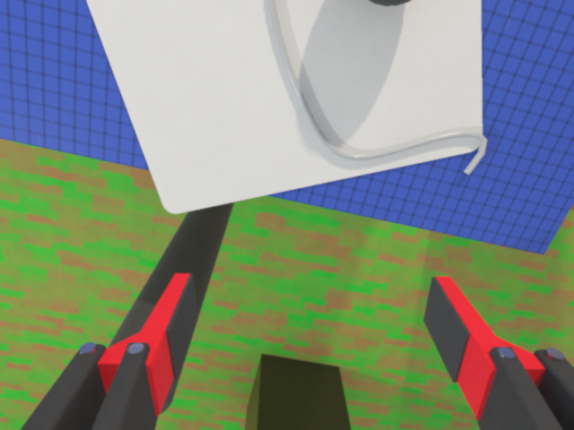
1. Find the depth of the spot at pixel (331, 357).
approximately 60 in
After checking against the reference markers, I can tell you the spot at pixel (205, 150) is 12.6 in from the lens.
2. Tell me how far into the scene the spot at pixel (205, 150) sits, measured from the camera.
12.6 in
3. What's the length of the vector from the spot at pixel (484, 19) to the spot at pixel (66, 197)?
approximately 51.3 in
